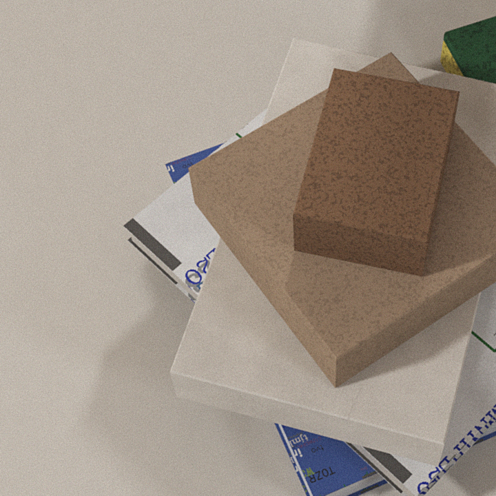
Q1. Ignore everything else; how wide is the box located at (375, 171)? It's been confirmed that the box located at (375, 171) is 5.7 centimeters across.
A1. 5.7 centimeters

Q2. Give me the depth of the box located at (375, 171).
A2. roughly 49 centimeters

